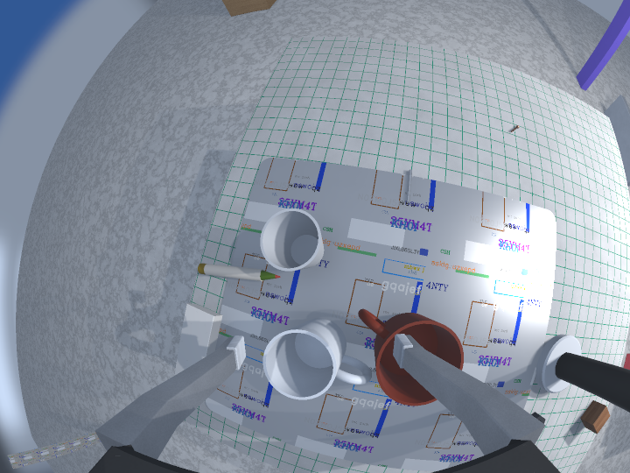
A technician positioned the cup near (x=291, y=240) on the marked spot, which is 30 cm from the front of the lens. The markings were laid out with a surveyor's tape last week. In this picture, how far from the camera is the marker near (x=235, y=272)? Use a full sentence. In camera coordinates, the marker near (x=235, y=272) has a depth of 30 cm.
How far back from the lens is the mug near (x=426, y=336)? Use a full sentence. The distance between the lens and the mug near (x=426, y=336) is 25 cm.
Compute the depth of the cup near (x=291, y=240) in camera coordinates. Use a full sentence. The camera is separated from the cup near (x=291, y=240) by 30 cm.
